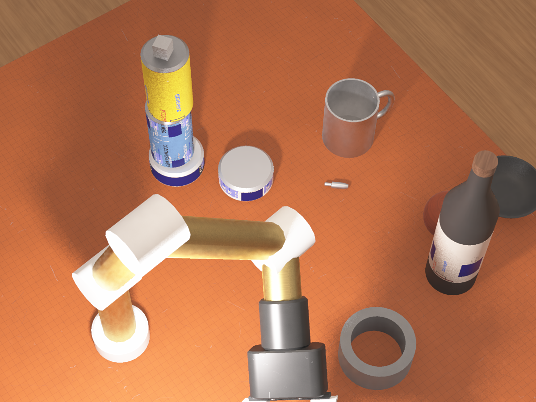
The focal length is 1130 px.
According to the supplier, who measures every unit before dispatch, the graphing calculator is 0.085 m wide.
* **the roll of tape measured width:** 0.1 m.
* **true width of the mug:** 0.09 m.
